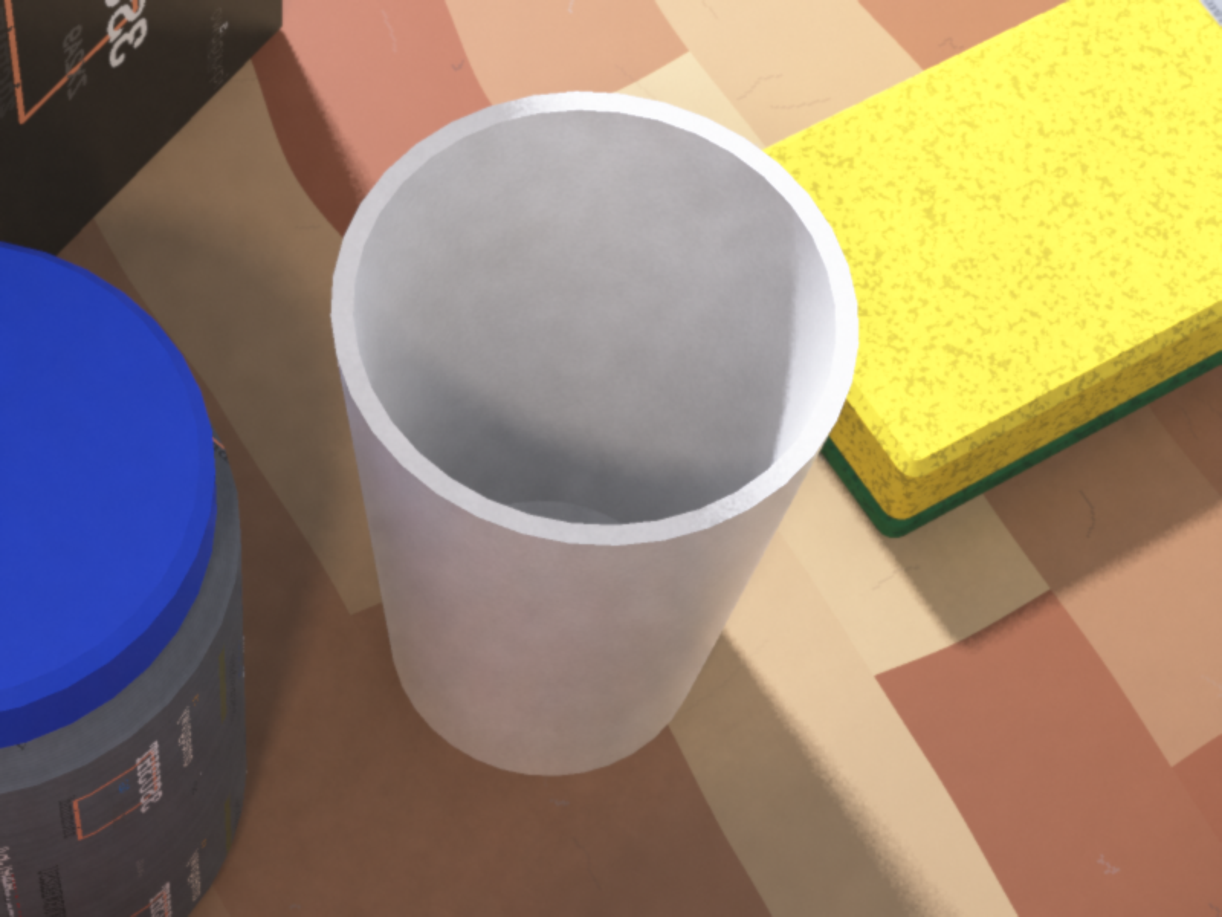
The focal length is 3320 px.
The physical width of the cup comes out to 70 mm.
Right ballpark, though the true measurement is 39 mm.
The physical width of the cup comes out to 39 mm.
